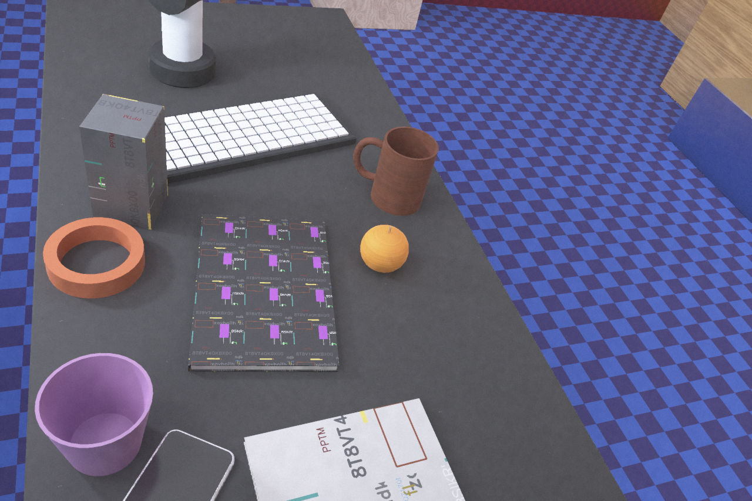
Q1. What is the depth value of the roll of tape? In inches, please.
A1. 27 inches

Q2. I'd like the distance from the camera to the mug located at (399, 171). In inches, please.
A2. 33 inches

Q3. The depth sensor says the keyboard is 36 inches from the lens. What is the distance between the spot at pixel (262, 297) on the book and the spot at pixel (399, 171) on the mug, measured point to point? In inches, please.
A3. 10 inches

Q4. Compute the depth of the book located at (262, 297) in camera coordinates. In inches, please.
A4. 28 inches

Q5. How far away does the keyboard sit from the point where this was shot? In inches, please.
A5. 36 inches

